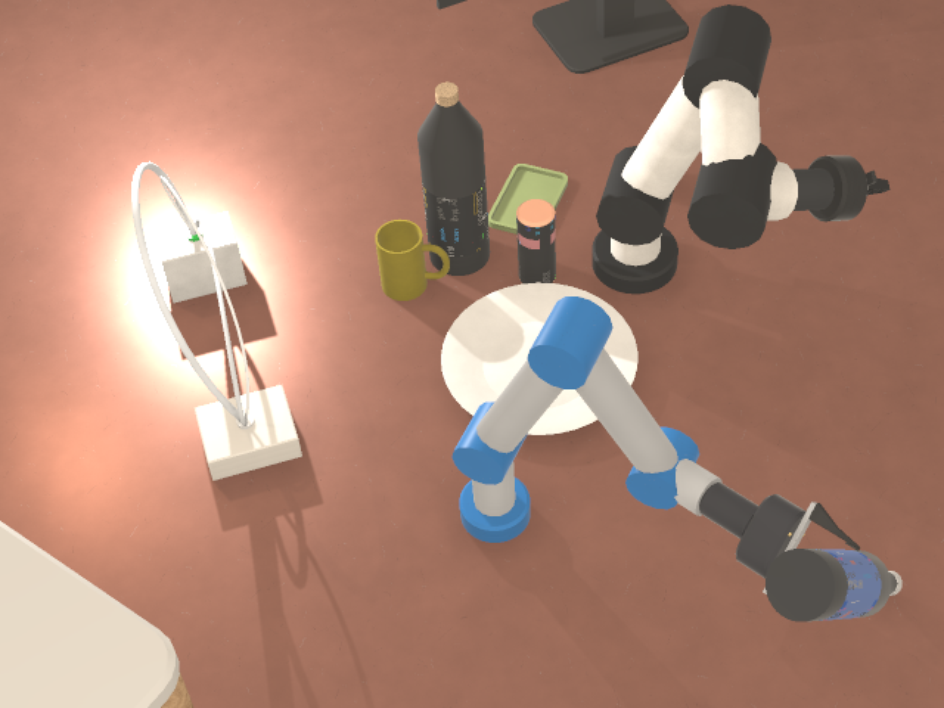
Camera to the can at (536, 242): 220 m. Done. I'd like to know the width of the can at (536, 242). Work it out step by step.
220 m can't be right, so I'll go by the picture.
Distance from the camera ≈ 218.7 cm
Endpoints: (518, 241), (555, 241)
Span in the image = 555 − 518 = 37 px
Focal length ≈ 1590 px
Physical span = distance from the camera × span in the image ÷ focal length = 218.7 × 37 ÷ 1590 = 5.1 cm
